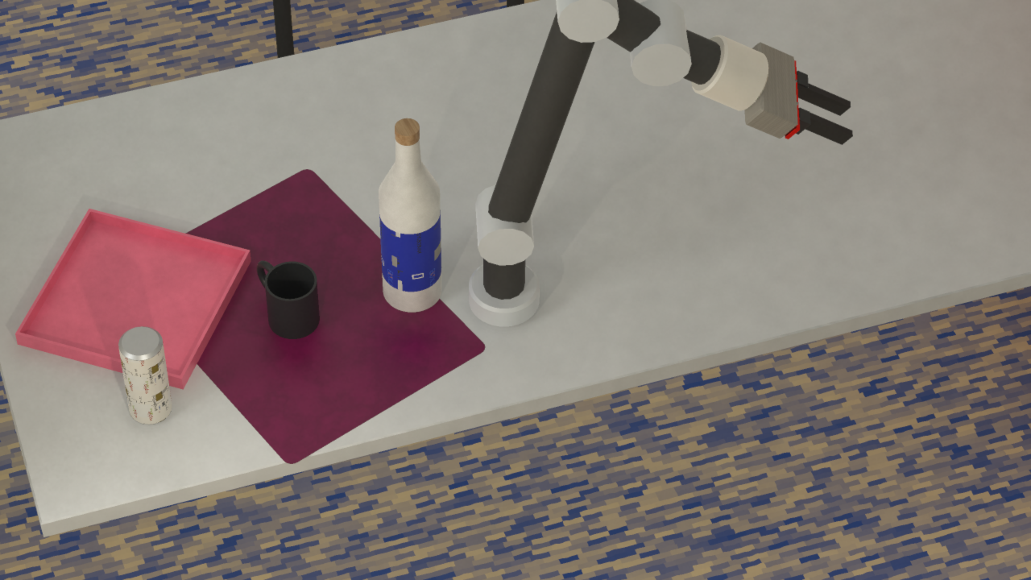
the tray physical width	0.8 feet
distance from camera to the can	10.7 feet
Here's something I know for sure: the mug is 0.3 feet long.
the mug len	0.3 feet
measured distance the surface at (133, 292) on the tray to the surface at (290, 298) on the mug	0.6 feet
